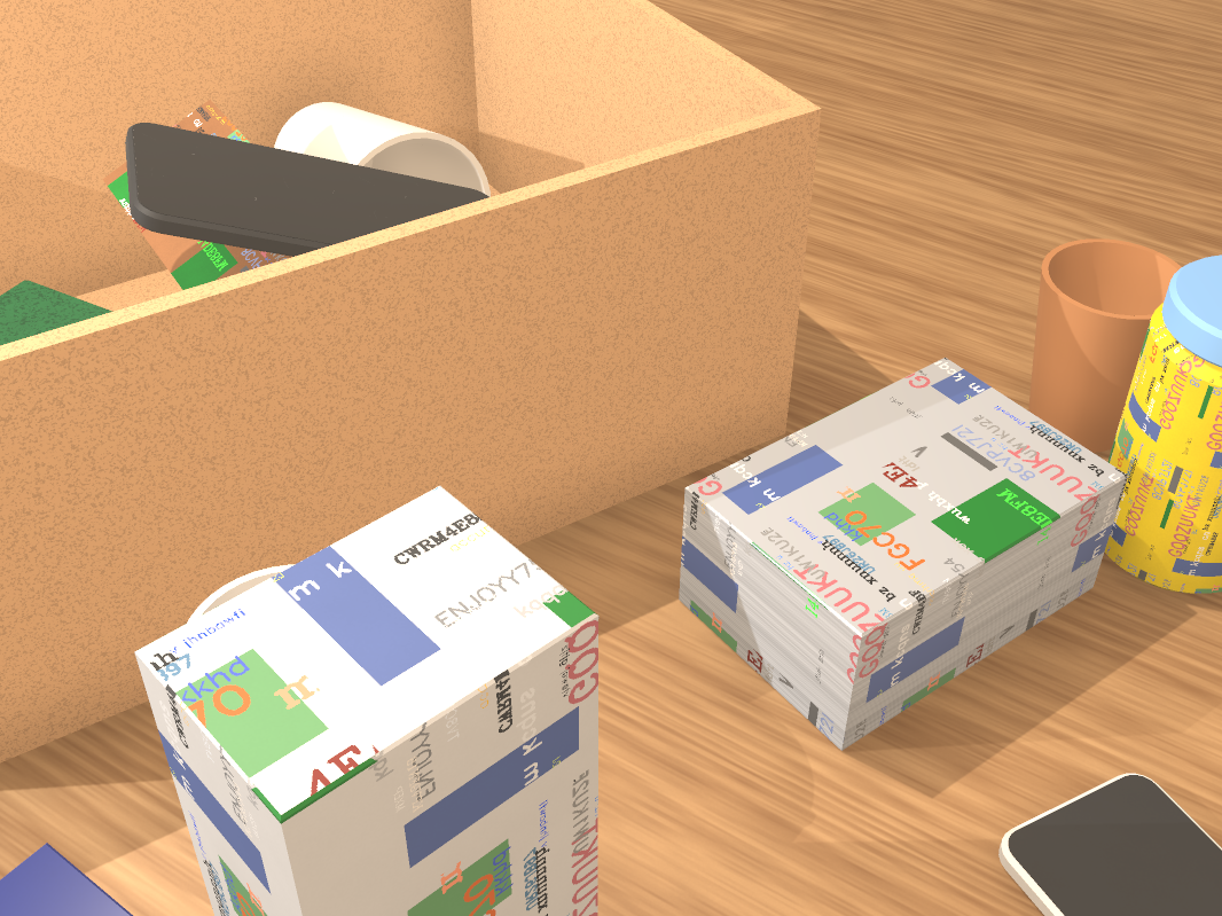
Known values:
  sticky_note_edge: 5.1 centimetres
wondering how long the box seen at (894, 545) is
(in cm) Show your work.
Distance ≈ 58.6 cm
Edges: (726, 643), (1056, 428)
Apparent size = √((1056 − 726)² + (643 − 428)²) = 394 px
Focal length ≈ 1440 px
True size = distance × apparent size / focal length = 58.6 × 394 / 1440 = 16.0 cm
